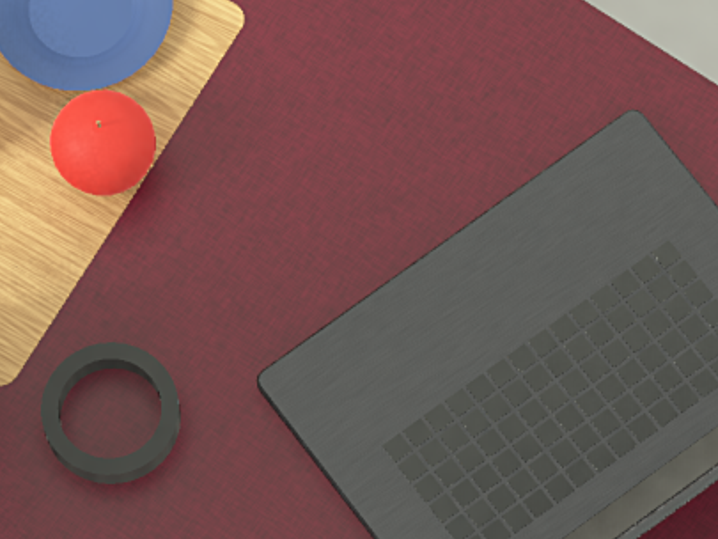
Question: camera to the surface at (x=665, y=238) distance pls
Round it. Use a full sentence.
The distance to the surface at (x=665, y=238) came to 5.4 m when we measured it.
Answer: The distance from the camera to the surface at (x=665, y=238) is 5.4 m.

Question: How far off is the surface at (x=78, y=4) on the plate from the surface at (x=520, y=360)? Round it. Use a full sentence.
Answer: Between the surface at (x=78, y=4) on the plate and the surface at (x=520, y=360), the distance is 0.6 m.

